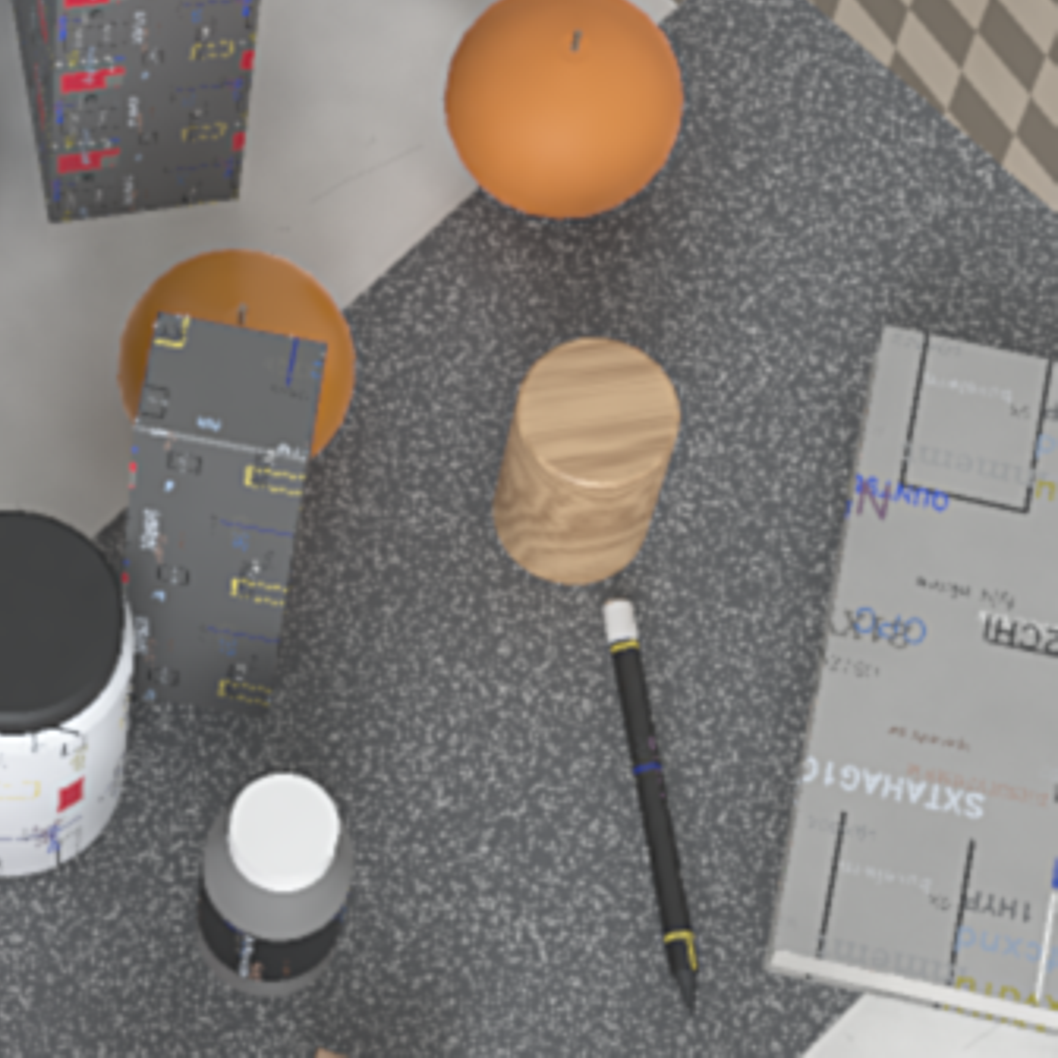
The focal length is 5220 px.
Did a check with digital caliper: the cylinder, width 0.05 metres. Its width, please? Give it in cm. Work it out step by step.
Real span ~ 5.0 cm (your figure)
Answer: 5.0 cm
